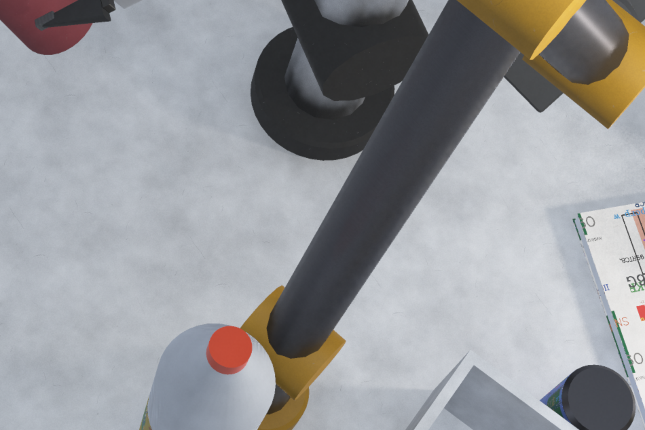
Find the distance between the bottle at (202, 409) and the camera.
I'd estimate 101.9 cm.
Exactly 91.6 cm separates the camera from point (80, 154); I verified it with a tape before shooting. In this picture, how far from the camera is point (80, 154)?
It's 91.6 cm away.
